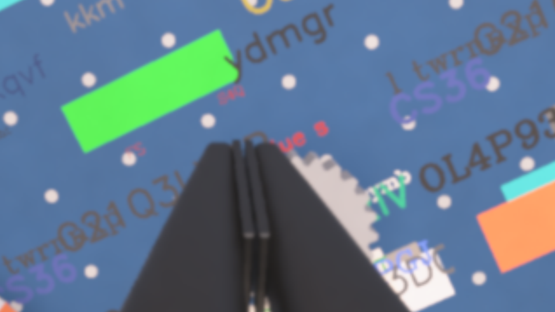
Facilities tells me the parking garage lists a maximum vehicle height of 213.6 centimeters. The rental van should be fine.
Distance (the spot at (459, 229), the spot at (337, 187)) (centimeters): 5.1
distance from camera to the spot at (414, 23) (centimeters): 23.3
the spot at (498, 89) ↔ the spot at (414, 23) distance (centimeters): 3.7
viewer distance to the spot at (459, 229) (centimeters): 24.8
